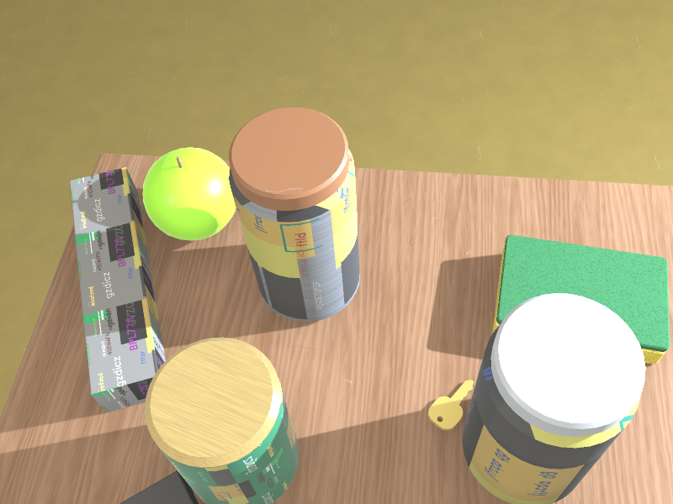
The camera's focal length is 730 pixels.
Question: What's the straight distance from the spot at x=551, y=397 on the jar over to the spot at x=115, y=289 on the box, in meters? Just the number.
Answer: 0.314

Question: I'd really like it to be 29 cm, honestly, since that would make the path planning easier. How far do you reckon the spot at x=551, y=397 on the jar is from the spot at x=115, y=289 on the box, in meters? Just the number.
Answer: 0.314

